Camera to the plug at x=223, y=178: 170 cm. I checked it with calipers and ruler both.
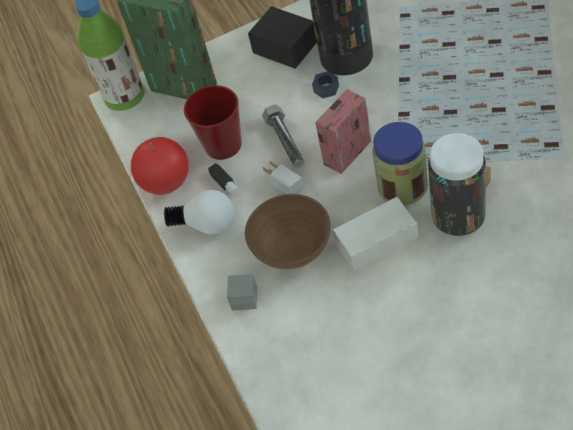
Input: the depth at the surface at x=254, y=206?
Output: 168 cm
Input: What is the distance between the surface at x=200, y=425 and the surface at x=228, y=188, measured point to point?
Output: 98 cm
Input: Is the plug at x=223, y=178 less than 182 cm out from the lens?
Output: yes
